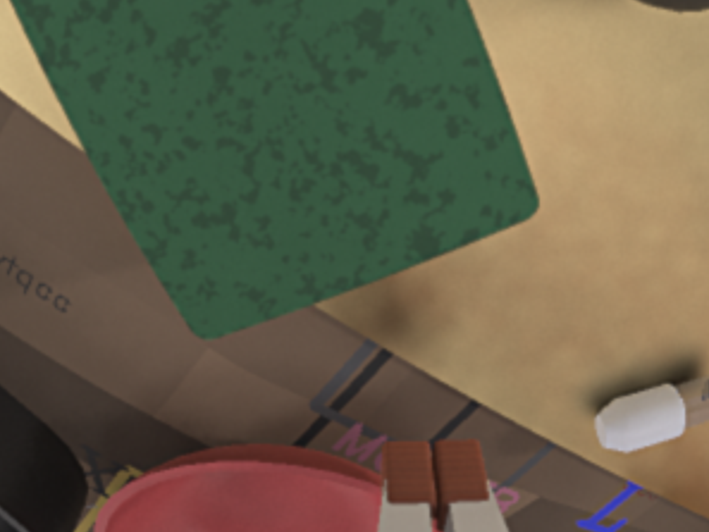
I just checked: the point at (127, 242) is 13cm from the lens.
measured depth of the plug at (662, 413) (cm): 14
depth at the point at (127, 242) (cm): 13
